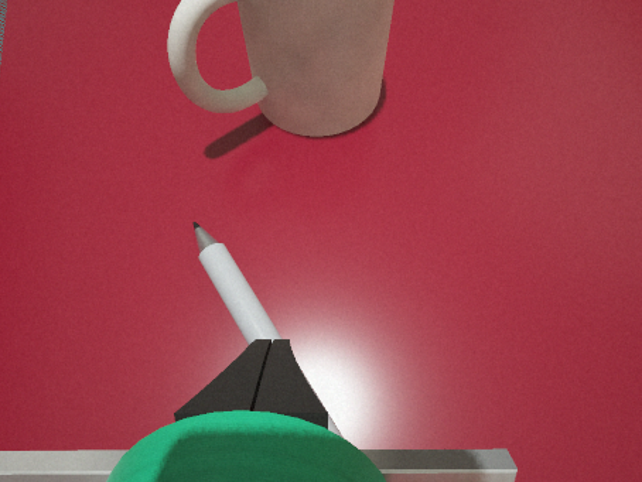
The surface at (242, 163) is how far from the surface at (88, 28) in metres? 0.145
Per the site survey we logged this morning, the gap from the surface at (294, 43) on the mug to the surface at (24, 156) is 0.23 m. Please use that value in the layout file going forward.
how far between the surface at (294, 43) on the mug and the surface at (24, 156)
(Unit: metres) 0.23
